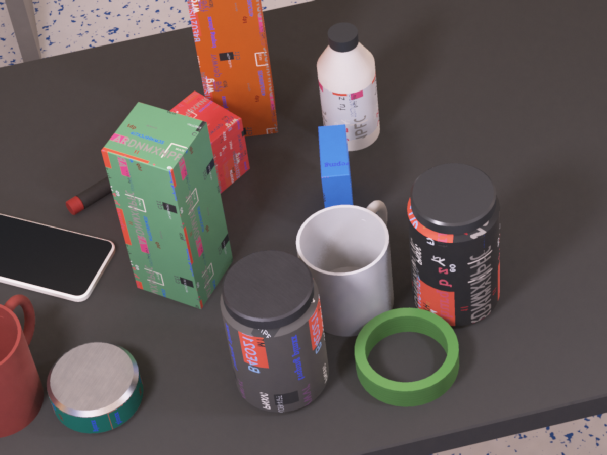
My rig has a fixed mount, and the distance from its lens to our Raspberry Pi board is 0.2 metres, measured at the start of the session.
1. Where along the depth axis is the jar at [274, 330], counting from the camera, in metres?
Around 1.38 metres.
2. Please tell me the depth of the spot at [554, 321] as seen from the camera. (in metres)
Close to 1.51 metres.
